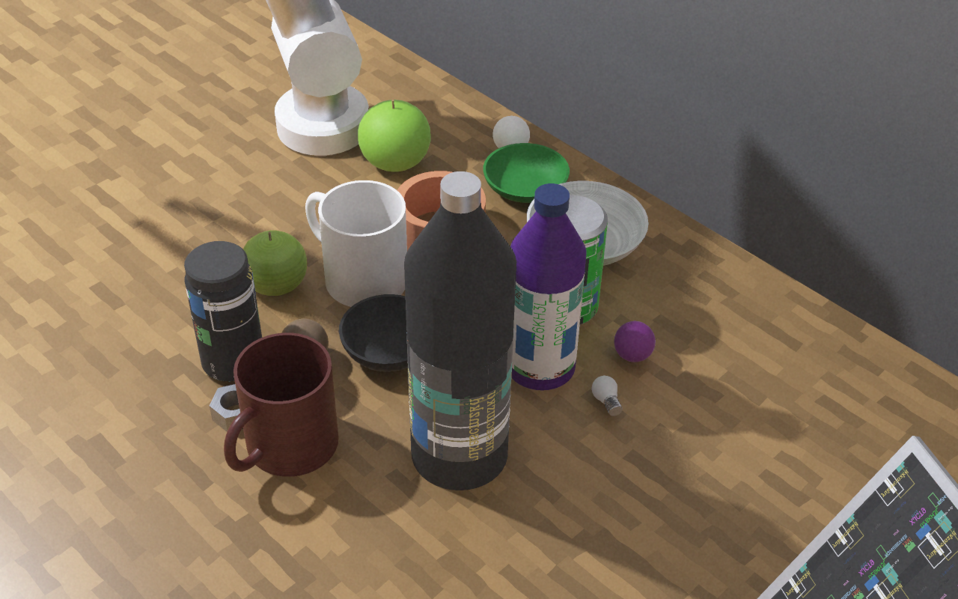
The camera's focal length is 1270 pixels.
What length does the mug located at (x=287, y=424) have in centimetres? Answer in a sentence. I make the mug located at (x=287, y=424) about 12.6 cm.
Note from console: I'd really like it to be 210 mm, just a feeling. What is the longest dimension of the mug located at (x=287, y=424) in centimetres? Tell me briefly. Somewhere around 12.6 cm.
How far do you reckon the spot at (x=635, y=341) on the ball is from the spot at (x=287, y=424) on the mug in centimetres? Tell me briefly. Approximately 34.4 cm.
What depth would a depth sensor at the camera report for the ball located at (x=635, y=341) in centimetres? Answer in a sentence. Its depth is about 121.4 cm.
